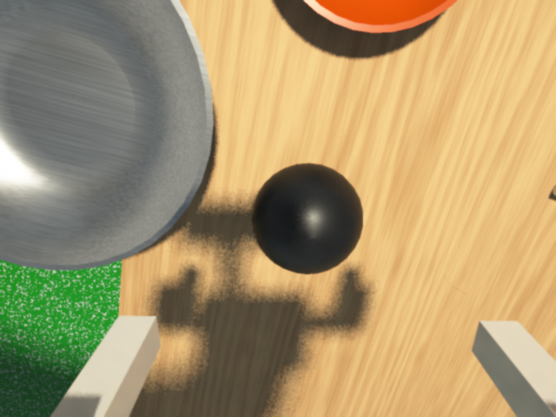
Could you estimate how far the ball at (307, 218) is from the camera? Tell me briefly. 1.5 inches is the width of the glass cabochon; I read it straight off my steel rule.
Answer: Depth: 6.1 inches.
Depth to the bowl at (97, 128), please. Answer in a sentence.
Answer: It's about 7.6 inches away.
